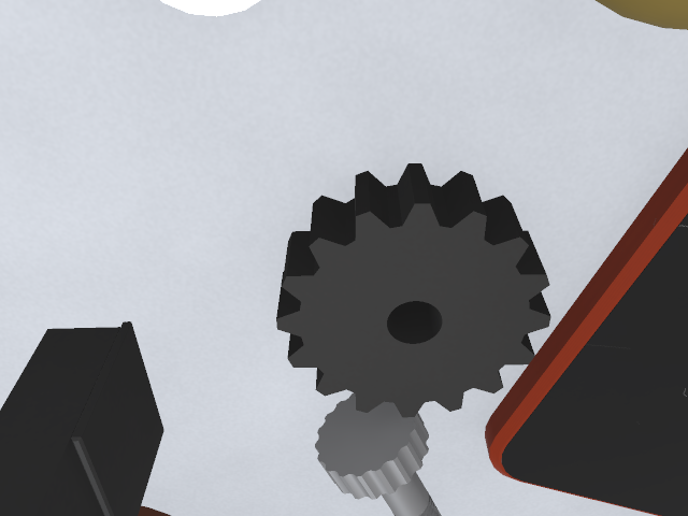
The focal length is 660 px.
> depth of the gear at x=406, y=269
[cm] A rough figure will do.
9 cm
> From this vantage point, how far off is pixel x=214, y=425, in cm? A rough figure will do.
13 cm
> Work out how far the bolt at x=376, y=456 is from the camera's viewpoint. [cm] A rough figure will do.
11 cm
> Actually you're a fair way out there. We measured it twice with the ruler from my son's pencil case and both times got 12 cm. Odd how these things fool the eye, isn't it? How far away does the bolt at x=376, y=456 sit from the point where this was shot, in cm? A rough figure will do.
12 cm
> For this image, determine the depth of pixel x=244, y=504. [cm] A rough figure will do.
16 cm
